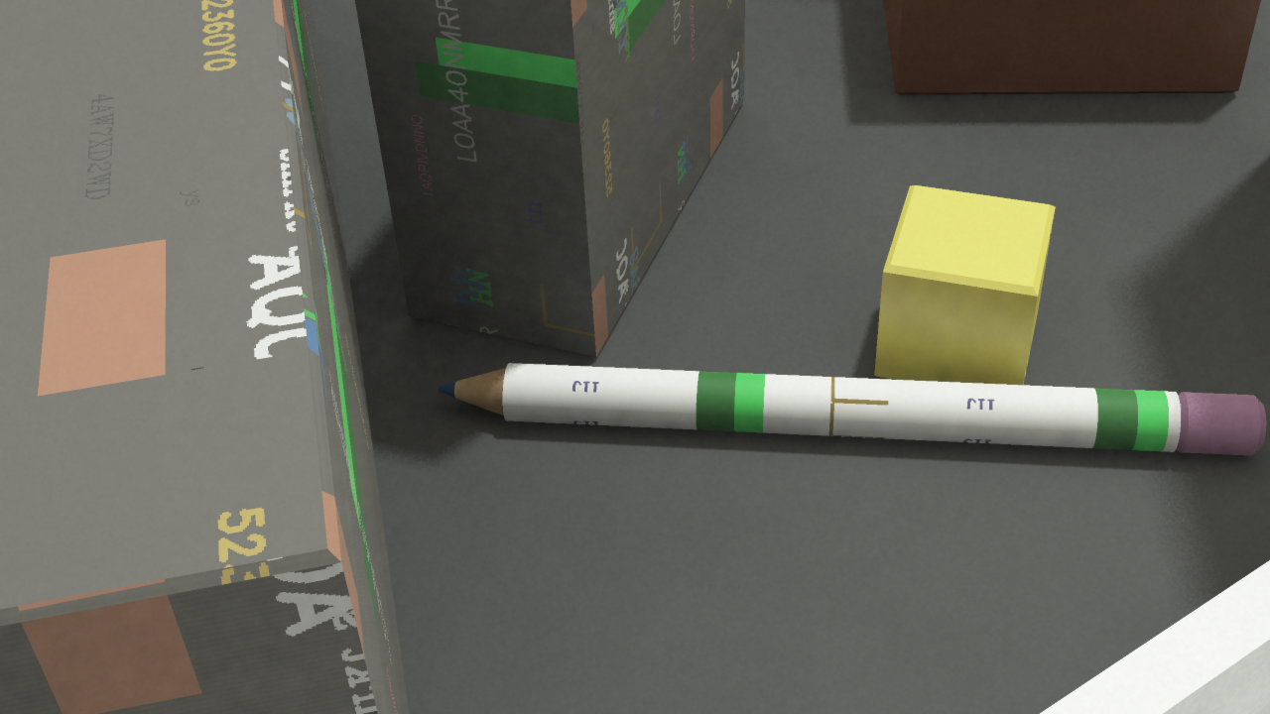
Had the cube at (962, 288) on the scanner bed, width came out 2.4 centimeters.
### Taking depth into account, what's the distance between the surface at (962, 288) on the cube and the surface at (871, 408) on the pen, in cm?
About 2.3 centimetres.

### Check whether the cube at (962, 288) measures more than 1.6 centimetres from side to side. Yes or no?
Yes.

